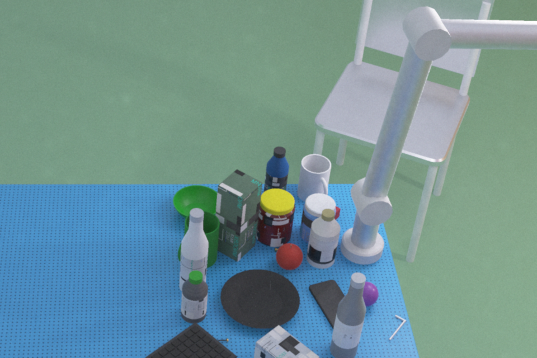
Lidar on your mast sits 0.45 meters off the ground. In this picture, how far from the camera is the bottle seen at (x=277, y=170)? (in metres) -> 2.57 meters.
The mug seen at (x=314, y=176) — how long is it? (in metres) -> 0.1 meters.
